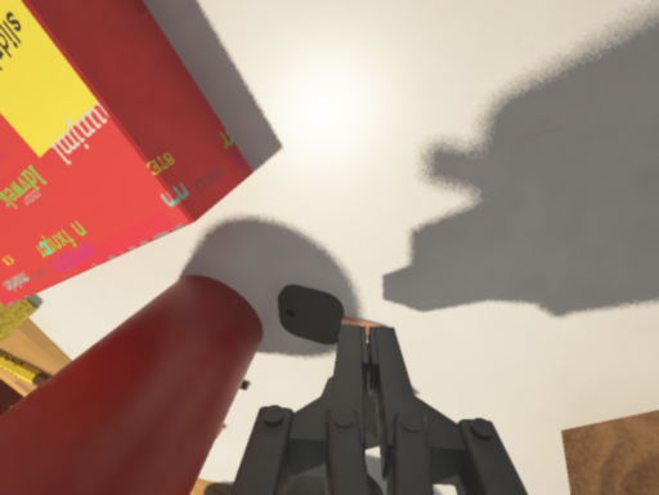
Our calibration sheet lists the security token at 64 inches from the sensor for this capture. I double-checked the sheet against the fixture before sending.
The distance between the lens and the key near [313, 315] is 5.6 inches.
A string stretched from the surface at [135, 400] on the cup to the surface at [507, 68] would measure 5.1 inches.
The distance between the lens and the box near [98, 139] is 3.5 inches.
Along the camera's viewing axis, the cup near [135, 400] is 4.3 inches out.
